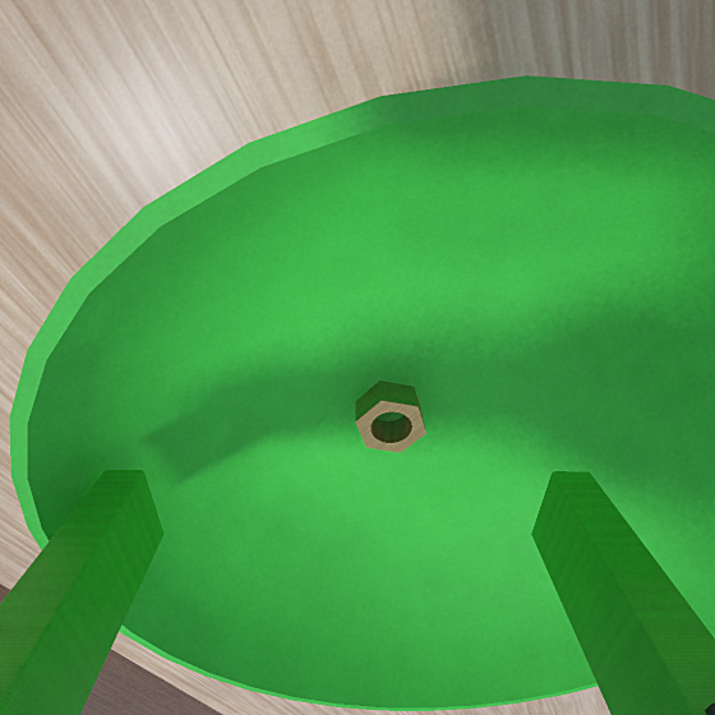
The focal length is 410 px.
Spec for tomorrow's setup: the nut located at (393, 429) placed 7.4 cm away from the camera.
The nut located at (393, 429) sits 13.3 cm from the camera.
